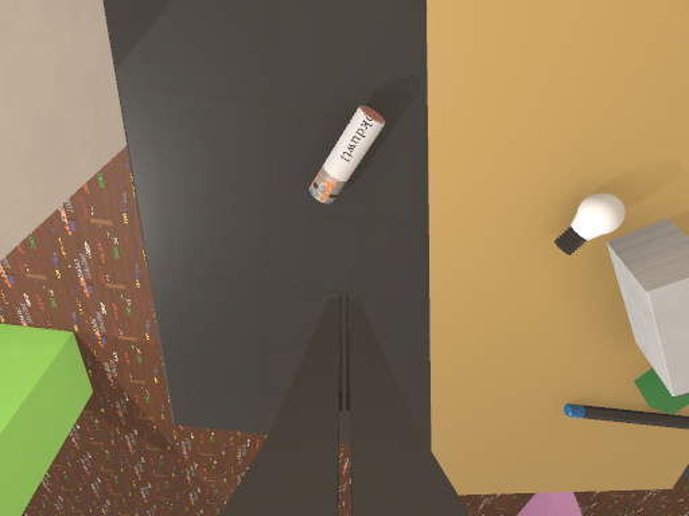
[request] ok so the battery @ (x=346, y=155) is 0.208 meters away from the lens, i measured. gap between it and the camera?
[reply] 0.208 meters
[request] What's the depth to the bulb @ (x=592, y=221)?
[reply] 0.219 meters
